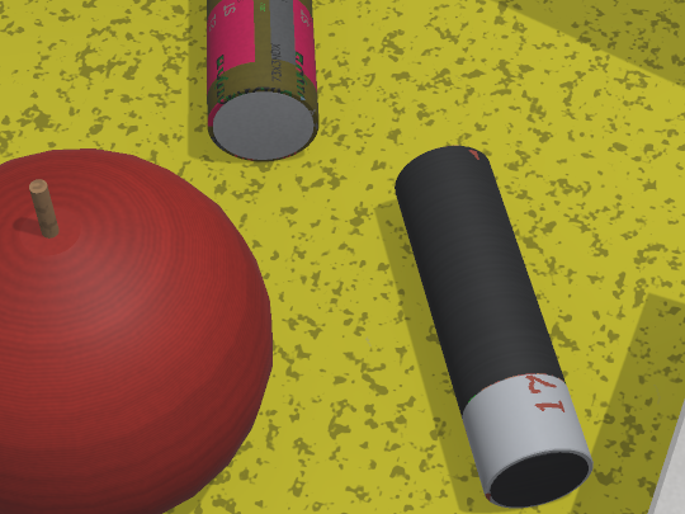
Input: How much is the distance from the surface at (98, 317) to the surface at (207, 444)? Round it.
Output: 3 centimeters
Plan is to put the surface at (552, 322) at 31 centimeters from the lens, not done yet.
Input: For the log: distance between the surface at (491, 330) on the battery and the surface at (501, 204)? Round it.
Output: 3 centimeters
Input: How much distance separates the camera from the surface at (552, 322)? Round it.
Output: 29 centimeters
